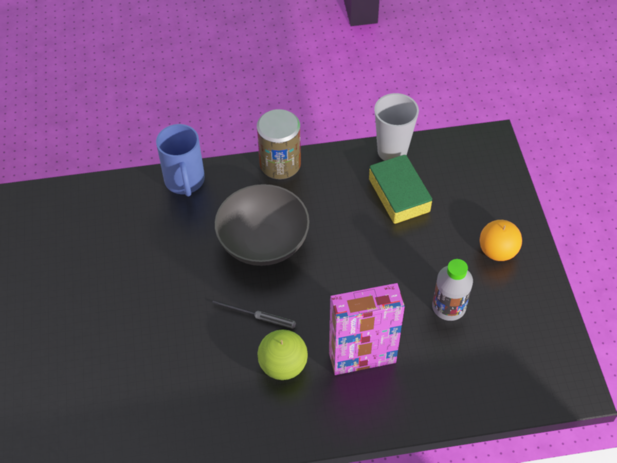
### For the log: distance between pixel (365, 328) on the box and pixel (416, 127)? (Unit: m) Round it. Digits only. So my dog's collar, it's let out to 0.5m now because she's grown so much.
1.4

